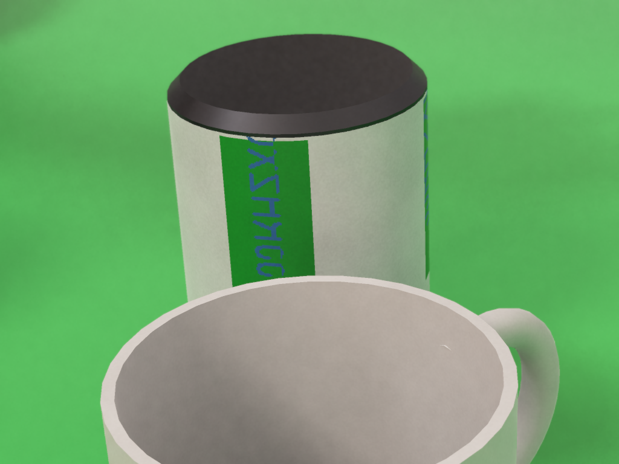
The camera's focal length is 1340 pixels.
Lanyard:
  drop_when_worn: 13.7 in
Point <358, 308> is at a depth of 13.2 in.
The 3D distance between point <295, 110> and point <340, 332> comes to 2.4 in.
